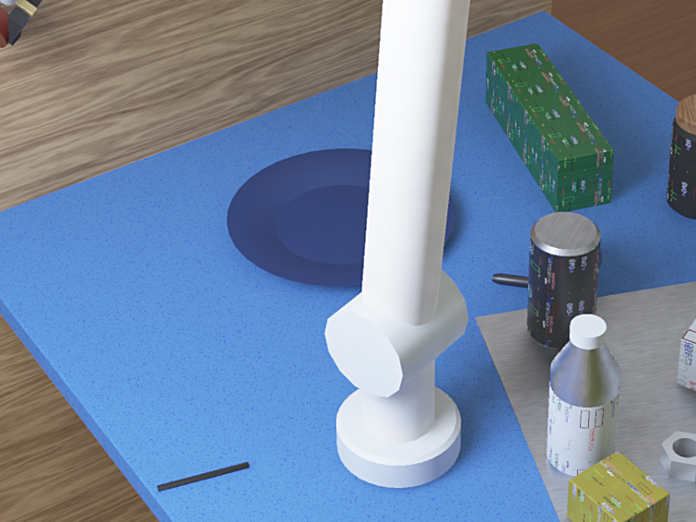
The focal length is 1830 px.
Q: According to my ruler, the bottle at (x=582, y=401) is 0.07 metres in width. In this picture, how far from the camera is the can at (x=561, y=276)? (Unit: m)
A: 2.06 metres
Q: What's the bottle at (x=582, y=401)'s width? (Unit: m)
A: 0.07 metres
